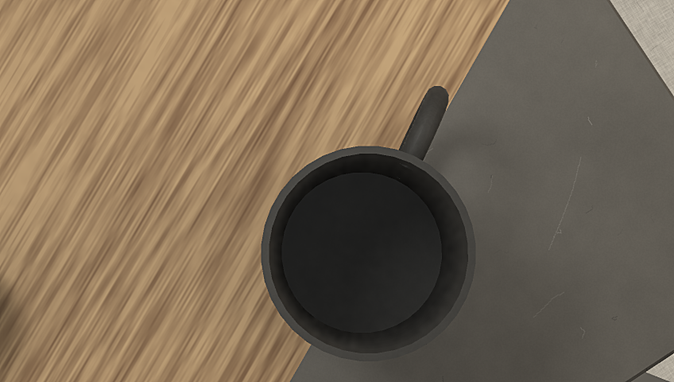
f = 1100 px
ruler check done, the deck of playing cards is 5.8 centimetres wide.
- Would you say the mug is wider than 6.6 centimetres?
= Yes.
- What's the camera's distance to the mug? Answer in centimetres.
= 52.4
